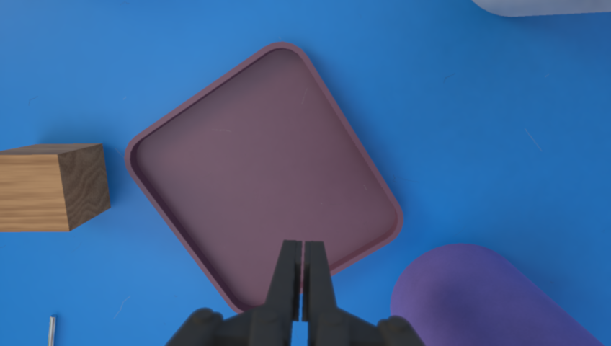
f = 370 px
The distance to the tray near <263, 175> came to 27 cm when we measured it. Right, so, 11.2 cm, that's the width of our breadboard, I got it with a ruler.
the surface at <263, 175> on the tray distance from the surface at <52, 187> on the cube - 13.1 cm
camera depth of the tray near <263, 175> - 27 cm
